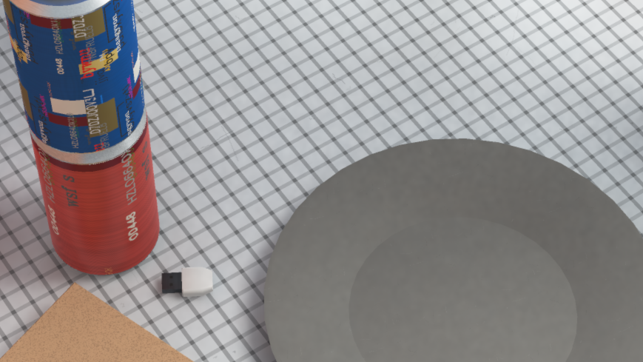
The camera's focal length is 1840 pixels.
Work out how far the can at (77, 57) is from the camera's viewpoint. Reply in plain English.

It's roughly 93.9 cm from the lens.

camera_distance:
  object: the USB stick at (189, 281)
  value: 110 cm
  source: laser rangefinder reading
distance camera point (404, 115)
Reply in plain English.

That's 118.4 cm.

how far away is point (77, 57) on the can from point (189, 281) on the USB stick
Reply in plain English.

20.7 cm

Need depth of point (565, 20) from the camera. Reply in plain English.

That's 123.2 cm.

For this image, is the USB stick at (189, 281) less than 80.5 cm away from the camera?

no

